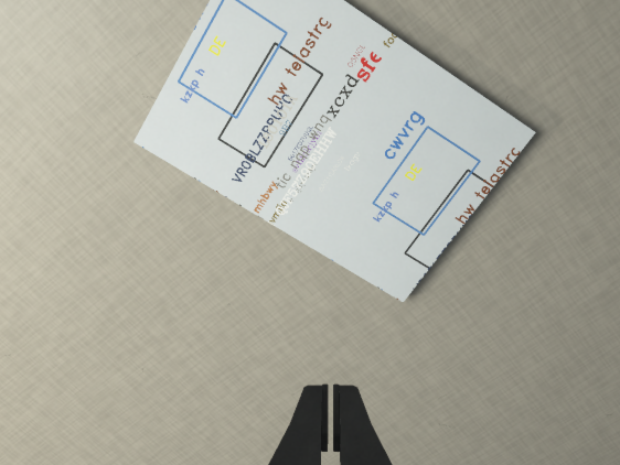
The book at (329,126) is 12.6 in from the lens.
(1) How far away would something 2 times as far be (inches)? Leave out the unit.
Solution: 25.2
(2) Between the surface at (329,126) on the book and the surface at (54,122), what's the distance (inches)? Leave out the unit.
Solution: 5.8
